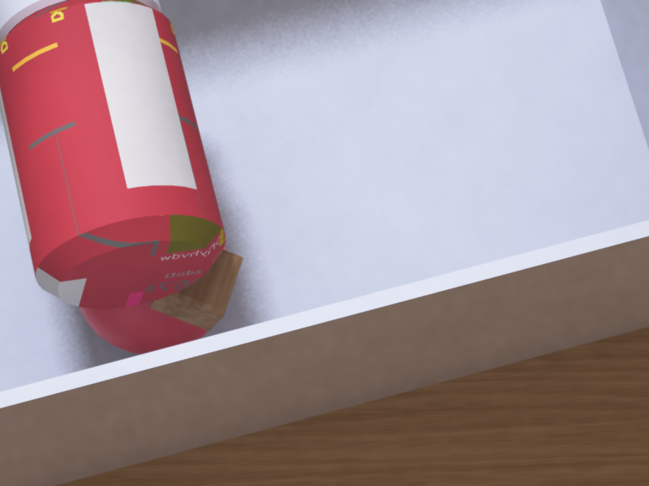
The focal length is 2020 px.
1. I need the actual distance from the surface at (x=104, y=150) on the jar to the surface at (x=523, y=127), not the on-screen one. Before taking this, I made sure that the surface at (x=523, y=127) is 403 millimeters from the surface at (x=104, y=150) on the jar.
I get 403 millimeters.
